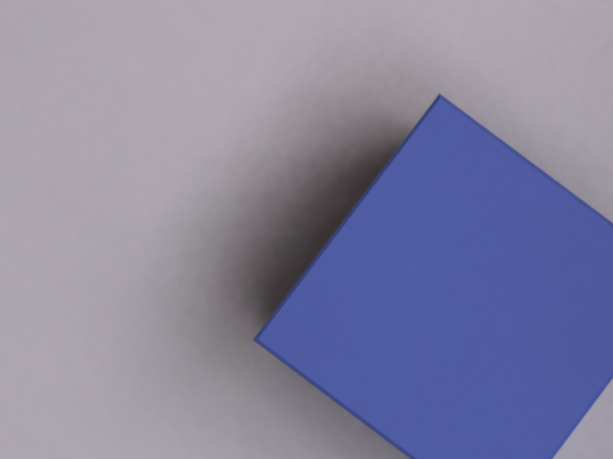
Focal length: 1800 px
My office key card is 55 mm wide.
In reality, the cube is 57 mm wide.
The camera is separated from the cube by 330 mm.
